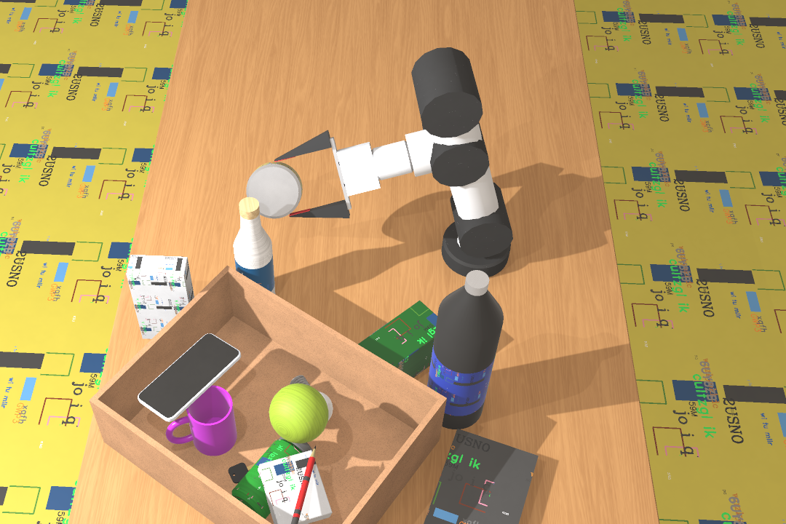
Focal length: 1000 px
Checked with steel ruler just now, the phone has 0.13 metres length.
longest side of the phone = 0.13 metres
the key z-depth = 1.27 metres
